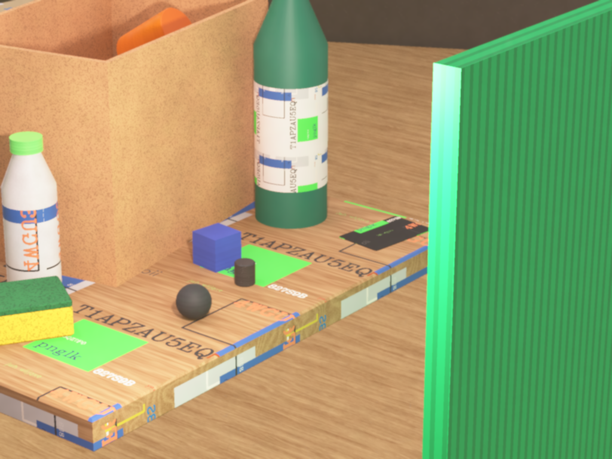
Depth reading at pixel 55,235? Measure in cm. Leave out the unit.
158.1
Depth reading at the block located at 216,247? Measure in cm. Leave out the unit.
164.8
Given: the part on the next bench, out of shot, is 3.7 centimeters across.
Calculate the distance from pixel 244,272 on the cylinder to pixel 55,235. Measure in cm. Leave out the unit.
18.1
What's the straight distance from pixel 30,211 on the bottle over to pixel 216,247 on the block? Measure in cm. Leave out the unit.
19.2
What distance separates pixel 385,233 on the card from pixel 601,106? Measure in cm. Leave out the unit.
58
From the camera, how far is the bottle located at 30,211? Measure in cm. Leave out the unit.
155.5
